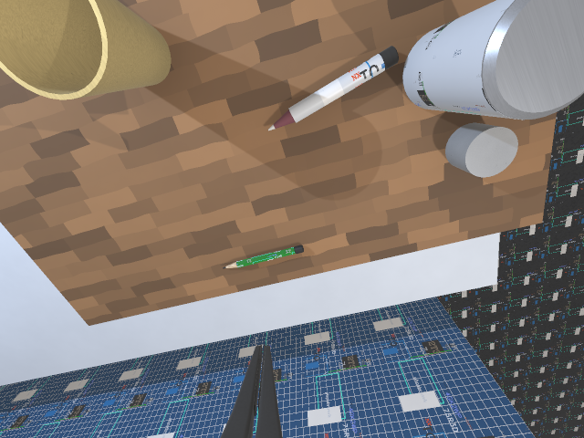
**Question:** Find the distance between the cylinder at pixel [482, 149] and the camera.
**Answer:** Close to 238 millimeters.

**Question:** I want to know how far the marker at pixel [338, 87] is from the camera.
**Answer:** Roughly 235 millimeters.

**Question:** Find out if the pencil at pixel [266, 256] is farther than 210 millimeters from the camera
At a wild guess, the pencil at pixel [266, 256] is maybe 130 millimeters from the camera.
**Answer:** Yes.

